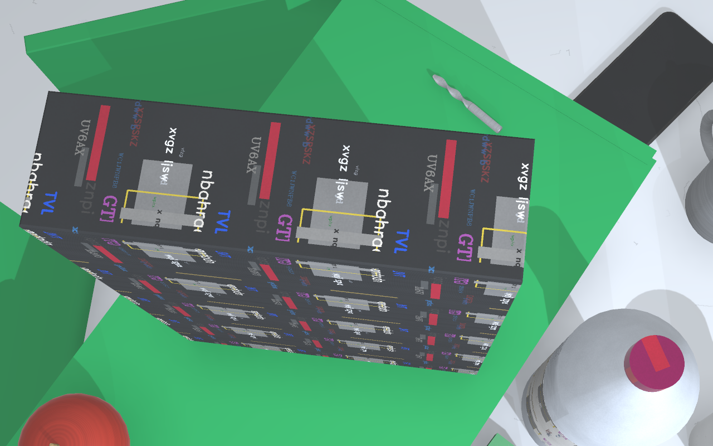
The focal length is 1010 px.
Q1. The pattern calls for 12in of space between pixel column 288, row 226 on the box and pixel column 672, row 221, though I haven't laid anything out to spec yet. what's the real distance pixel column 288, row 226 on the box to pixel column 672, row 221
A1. ~23.9in

